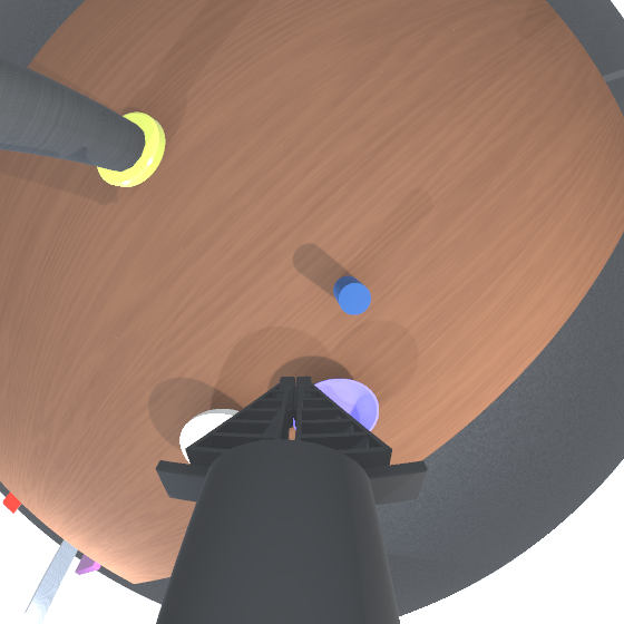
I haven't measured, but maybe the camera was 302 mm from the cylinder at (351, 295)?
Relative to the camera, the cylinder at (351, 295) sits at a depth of 272 mm.
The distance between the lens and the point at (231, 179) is 277 mm.
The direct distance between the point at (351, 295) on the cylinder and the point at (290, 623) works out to 256 mm.
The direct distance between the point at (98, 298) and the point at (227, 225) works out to 201 mm.
